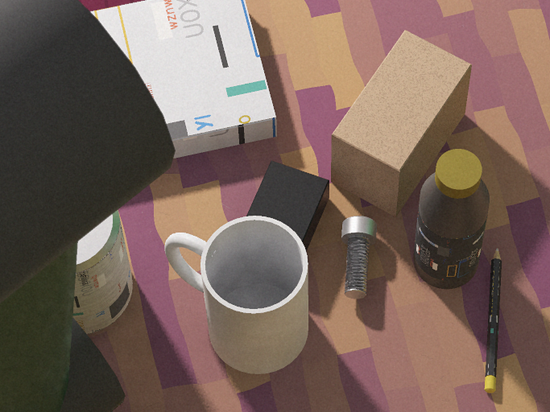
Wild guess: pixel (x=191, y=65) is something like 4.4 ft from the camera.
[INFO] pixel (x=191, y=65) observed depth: 4.6 ft
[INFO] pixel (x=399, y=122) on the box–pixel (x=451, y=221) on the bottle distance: 0.3 ft
